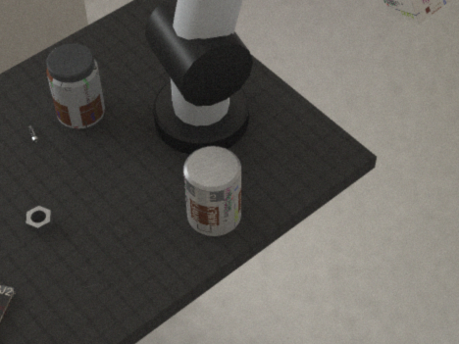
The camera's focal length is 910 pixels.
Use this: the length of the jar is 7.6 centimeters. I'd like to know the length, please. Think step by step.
Actual span ≈ 7.6 cm (given)
No estimate is needed, so the answer is 7.6 cm.
